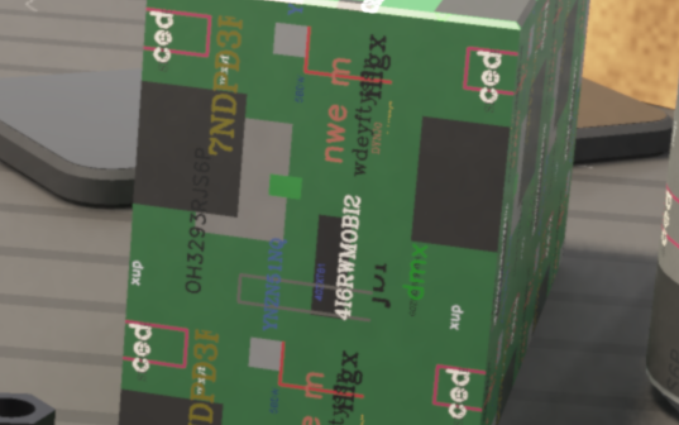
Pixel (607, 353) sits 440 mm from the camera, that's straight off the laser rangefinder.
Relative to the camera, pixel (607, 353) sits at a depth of 440 mm.
